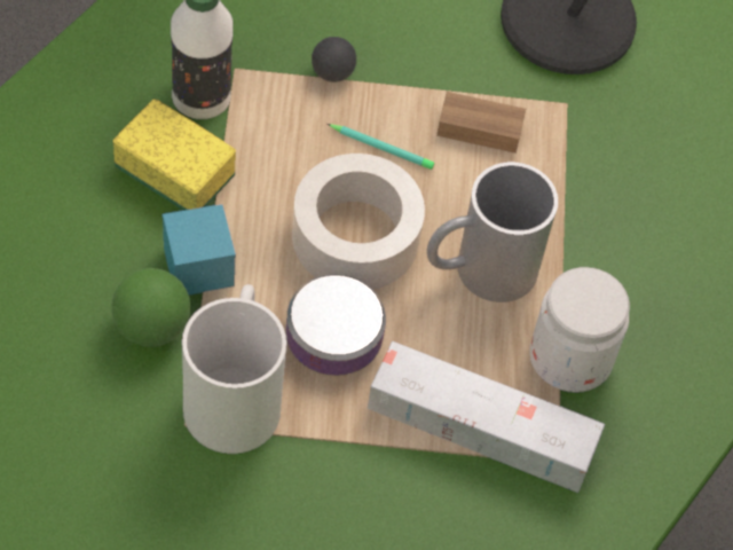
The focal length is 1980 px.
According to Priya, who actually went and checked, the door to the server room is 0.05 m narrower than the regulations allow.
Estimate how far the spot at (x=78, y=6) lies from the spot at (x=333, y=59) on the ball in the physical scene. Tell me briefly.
Roughly 1.06 m in a straight line.
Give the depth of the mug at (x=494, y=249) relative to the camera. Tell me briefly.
Estimated at 1.68 m.
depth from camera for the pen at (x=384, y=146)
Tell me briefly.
Its depth is about 1.82 m.
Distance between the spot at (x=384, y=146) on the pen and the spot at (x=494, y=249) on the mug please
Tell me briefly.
Just about 0.19 m.
